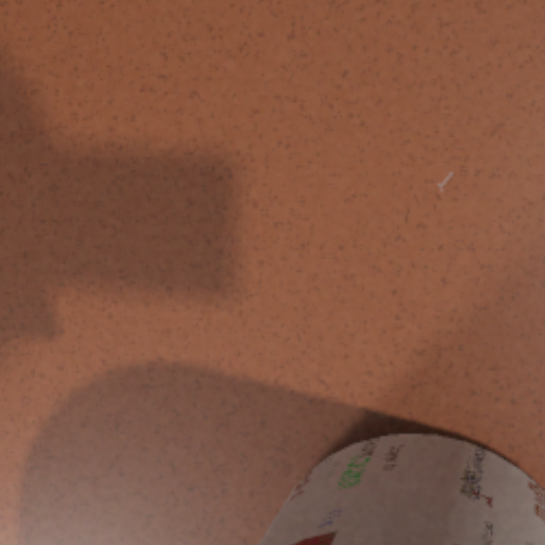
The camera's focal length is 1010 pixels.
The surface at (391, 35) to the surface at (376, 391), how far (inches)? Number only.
3.2
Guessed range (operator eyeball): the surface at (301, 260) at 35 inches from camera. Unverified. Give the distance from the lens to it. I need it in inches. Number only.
9.3
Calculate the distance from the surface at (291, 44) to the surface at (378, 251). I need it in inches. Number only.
2
